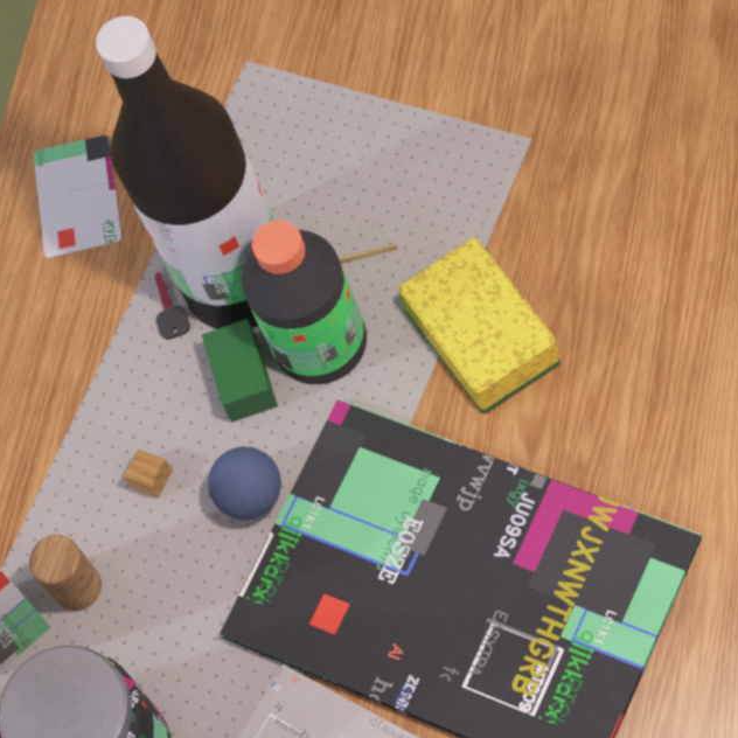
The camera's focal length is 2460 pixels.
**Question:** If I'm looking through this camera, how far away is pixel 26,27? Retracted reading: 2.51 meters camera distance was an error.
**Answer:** Its depth is about 2.69 meters.

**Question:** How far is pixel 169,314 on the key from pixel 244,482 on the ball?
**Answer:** That's roughly 0.16 meters.

